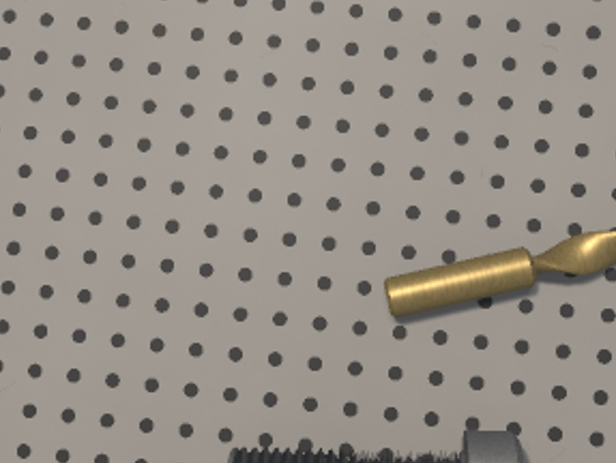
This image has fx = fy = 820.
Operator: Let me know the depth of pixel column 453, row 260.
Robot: Measured from the camera, pixel column 453, row 260 is 250 mm away.
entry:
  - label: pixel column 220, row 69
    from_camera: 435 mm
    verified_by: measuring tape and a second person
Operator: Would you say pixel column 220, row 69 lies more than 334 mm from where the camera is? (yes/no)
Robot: Yes
